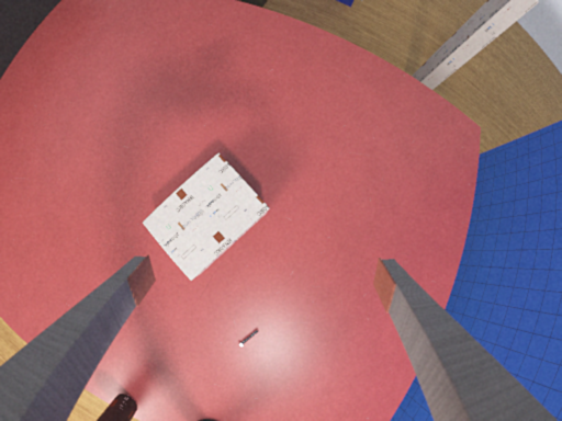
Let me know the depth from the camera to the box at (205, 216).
Around 355 millimetres.
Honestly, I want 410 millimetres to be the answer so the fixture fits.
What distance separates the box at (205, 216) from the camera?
Around 355 millimetres.
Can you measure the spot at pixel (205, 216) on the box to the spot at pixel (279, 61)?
Around 369 millimetres.
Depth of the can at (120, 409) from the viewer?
Around 316 millimetres.
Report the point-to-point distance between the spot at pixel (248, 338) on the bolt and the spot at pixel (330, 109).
Around 466 millimetres.
